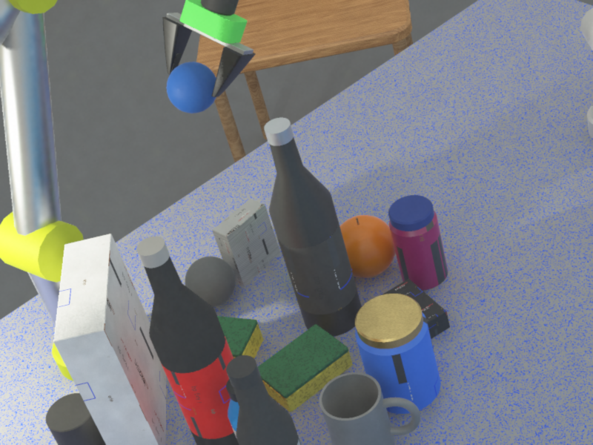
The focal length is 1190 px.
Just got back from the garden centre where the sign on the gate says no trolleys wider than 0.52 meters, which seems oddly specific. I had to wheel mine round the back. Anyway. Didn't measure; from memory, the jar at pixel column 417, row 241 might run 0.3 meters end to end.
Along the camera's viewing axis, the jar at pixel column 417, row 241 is 1.45 meters out.
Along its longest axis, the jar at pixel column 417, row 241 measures 0.12 meters.
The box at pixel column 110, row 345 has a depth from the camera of 1.27 meters.
